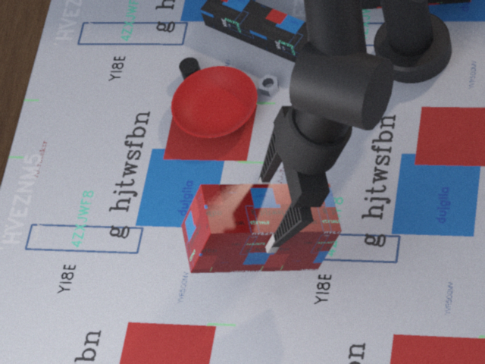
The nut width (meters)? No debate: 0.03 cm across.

0.03 cm can't be right. It looks like about 0.03 m.

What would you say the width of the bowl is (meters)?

0.12 m

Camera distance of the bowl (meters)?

2.41 m

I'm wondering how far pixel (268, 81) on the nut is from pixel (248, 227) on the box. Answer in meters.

0.41 m

